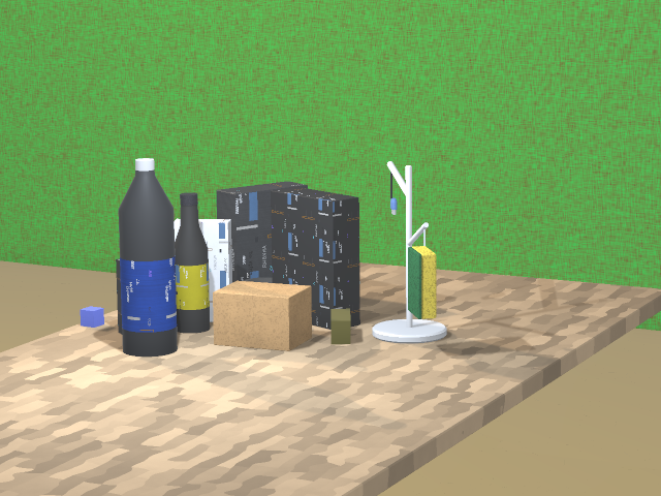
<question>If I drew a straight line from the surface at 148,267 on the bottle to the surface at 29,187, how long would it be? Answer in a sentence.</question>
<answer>A straight line from the surface at 148,267 on the bottle to the surface at 29,187 would be 440 centimeters long.</answer>
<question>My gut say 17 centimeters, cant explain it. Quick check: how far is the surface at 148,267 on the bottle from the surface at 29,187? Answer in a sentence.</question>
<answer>The vector from the surface at 148,267 on the bottle to the surface at 29,187 has a length of 440 centimeters.</answer>
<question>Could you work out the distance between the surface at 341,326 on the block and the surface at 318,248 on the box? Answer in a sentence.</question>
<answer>A string stretched from the surface at 341,326 on the block to the surface at 318,248 on the box would measure 17 centimeters.</answer>
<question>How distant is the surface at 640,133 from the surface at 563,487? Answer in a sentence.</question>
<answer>The direct distance between the surface at 563,487 and the surface at 640,133 works out to 181 centimeters.</answer>
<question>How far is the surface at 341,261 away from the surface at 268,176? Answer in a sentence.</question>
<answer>Between the surface at 341,261 and the surface at 268,176, the distance is 364 centimeters.</answer>
